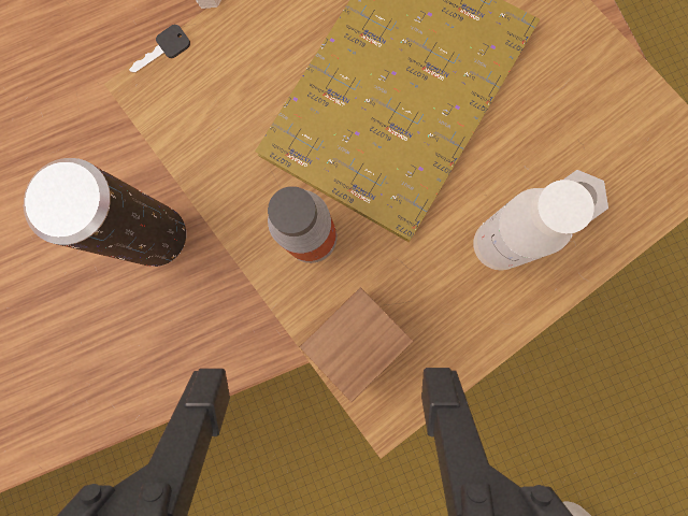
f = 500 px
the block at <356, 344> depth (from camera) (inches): 13
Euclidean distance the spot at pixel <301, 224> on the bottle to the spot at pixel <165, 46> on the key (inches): 9.9
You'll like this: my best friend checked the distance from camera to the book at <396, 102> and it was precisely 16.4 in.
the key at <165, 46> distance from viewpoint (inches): 17.4
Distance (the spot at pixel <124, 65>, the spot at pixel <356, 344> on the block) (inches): 13
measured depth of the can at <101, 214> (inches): 11.6
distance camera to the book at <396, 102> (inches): 16.4
